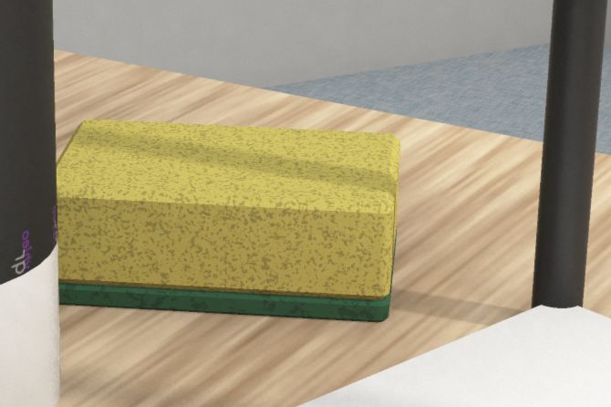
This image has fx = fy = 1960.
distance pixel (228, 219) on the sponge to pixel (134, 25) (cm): 300
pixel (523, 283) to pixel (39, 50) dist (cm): 17
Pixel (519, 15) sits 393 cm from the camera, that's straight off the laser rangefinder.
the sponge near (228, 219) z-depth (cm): 51
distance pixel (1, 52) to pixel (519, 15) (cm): 356
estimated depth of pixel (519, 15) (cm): 393
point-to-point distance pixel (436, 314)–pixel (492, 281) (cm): 3
